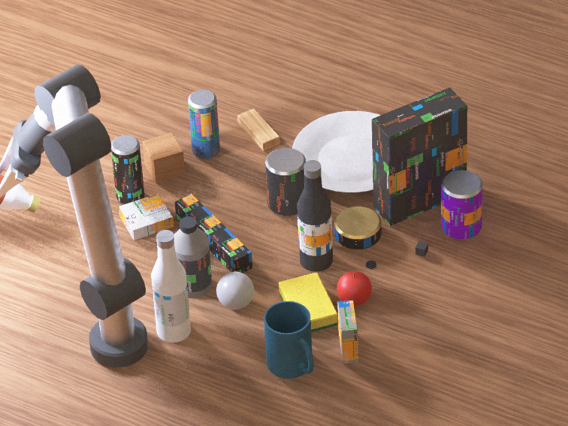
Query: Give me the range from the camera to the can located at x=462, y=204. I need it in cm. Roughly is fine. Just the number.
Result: 503
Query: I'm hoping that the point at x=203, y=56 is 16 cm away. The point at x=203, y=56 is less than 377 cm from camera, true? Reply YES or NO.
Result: NO
